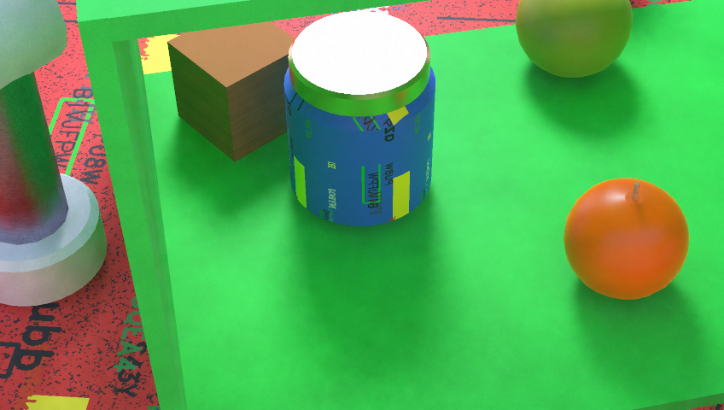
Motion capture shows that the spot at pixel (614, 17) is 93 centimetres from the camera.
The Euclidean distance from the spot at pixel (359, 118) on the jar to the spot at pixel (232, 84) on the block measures 12 centimetres.
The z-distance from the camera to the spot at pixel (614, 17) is 93 centimetres.
